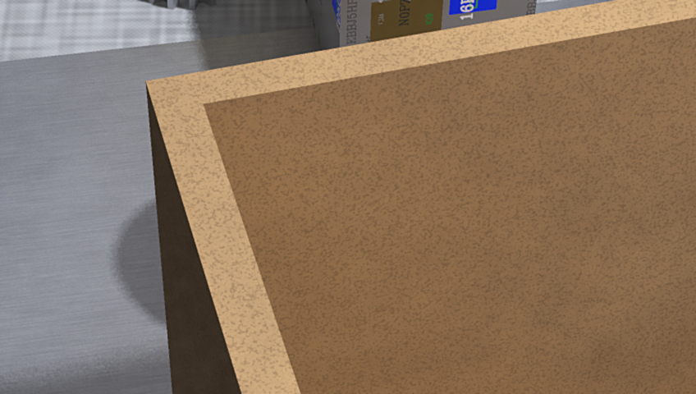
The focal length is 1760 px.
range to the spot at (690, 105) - 472 mm
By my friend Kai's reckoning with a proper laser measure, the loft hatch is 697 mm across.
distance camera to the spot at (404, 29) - 653 mm
